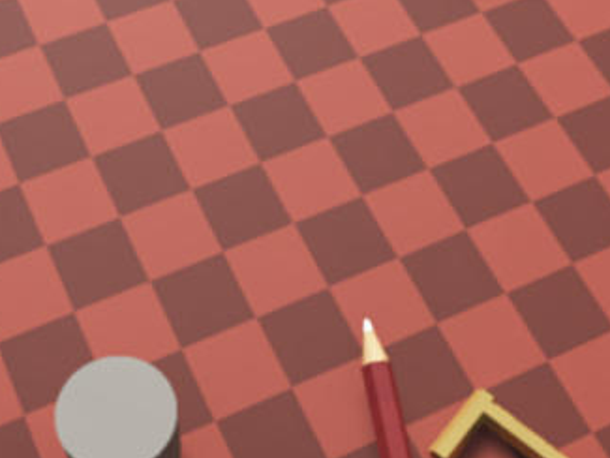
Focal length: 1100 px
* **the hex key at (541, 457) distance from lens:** 24.1 centimetres
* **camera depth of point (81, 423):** 21.5 centimetres
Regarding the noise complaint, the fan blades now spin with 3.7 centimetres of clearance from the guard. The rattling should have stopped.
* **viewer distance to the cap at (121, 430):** 21.5 centimetres
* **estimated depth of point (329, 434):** 24.5 centimetres
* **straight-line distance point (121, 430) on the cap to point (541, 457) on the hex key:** 9.2 centimetres
